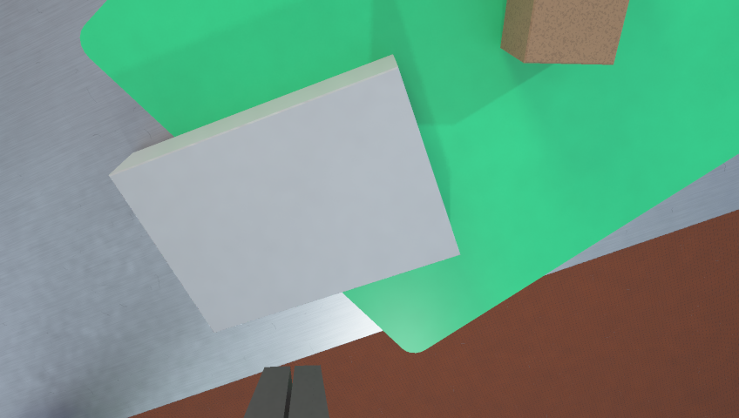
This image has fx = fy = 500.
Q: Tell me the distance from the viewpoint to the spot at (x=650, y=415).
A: 1.685 meters
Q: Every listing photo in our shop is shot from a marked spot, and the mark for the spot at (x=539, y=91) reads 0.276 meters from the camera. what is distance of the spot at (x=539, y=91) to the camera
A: 0.276 meters
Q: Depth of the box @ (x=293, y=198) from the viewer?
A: 0.264 meters
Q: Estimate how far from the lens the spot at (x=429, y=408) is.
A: 1.52 meters
